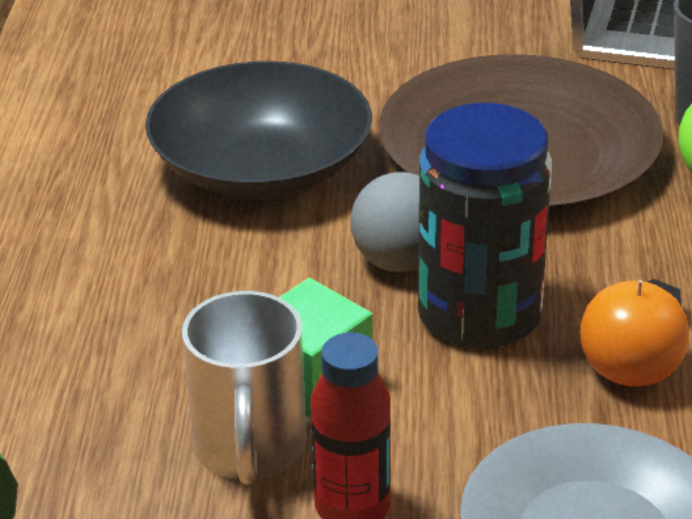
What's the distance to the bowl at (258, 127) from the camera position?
125 cm
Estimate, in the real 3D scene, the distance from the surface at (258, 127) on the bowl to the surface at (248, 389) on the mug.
38.2 cm
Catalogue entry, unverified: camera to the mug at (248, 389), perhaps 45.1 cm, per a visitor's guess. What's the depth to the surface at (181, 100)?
123.1 cm
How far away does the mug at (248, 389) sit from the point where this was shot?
90.8 cm
